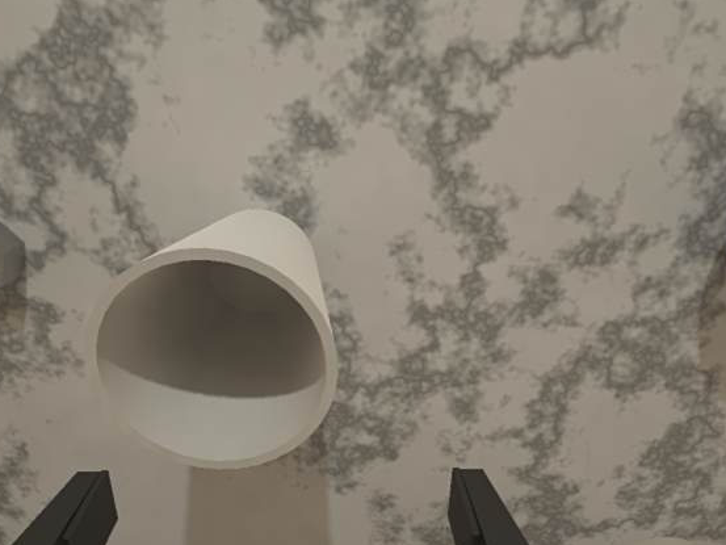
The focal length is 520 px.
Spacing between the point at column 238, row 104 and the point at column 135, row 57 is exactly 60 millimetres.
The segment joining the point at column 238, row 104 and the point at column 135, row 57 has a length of 60 millimetres.
